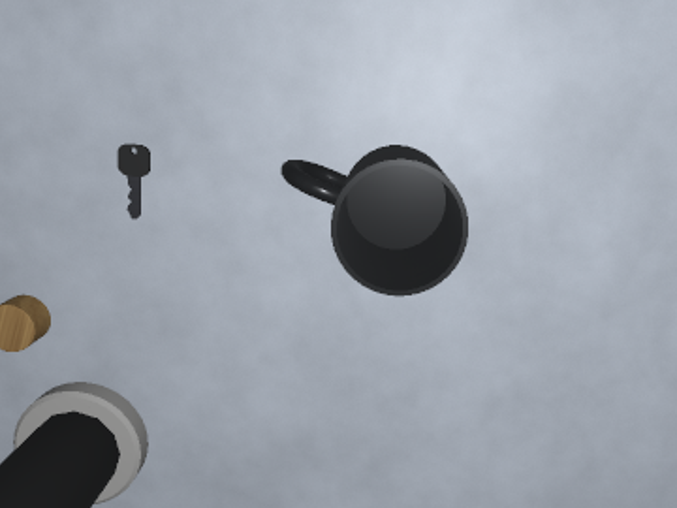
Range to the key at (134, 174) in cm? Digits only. 49.6
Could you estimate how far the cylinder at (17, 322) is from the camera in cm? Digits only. 49.8
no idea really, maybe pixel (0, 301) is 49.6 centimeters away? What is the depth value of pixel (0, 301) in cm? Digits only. 52.4
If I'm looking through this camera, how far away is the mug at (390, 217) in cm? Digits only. 49.1
